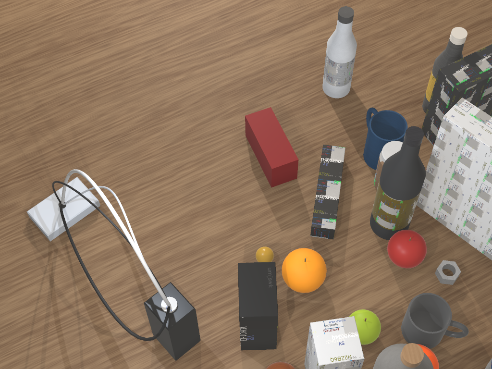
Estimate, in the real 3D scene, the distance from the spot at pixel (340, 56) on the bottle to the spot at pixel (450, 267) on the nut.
1.5 feet

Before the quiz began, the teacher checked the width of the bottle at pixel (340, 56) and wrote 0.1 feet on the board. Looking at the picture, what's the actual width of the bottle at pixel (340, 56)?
0.1 feet

